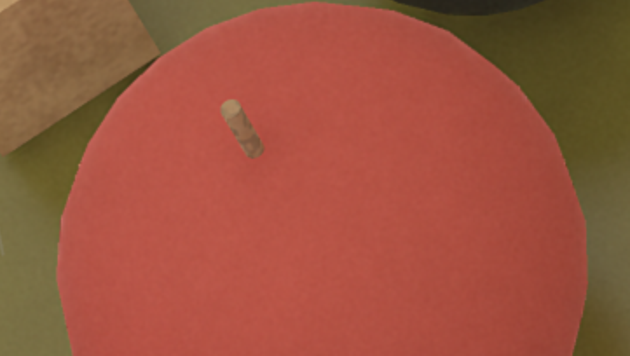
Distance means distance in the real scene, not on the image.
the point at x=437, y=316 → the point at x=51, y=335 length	9 centimeters
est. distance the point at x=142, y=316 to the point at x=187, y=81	3 centimeters
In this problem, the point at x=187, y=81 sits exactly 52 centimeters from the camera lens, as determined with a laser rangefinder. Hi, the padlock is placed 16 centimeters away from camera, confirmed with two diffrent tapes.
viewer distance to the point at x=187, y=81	52 centimeters
